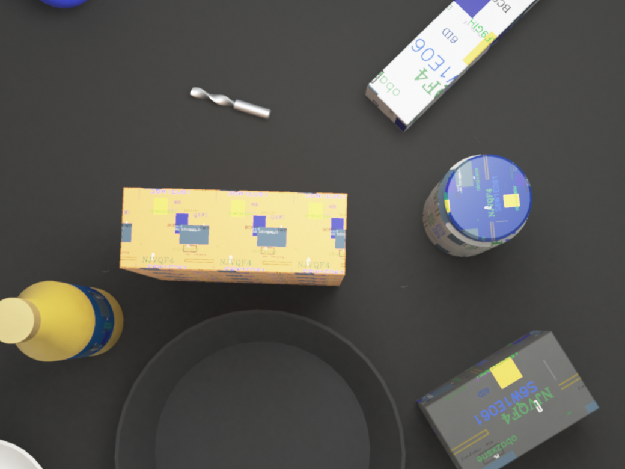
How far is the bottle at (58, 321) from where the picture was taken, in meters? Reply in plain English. I'd say 0.727 m.
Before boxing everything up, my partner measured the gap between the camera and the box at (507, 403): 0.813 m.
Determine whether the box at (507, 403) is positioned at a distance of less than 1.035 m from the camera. yep
